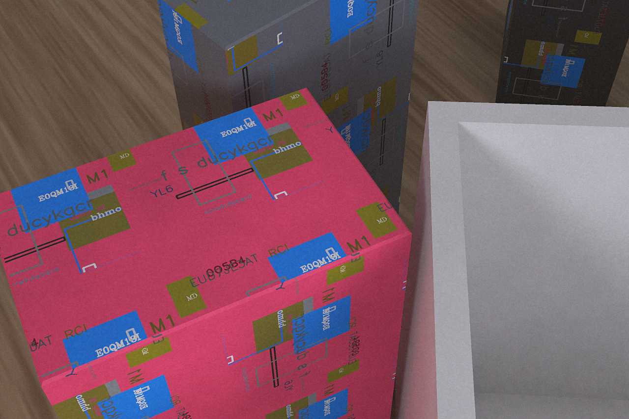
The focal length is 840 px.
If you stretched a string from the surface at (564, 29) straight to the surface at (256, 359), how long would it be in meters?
~0.286m
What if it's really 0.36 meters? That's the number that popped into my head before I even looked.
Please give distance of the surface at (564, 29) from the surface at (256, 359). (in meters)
~0.286m
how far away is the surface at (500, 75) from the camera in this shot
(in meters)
~0.483m
